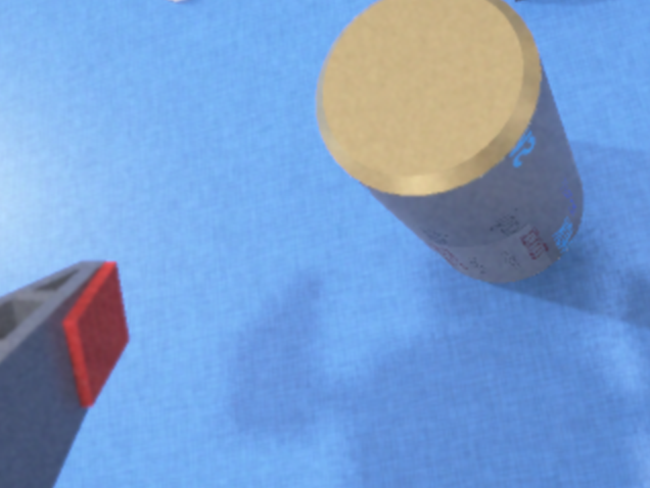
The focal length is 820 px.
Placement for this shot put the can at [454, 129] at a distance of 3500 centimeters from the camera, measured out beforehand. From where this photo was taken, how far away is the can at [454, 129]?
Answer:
About 21.6 centimeters, going by the photo. Is 3500 centimeters a typo?
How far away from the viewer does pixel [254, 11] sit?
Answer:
~40.7 centimeters
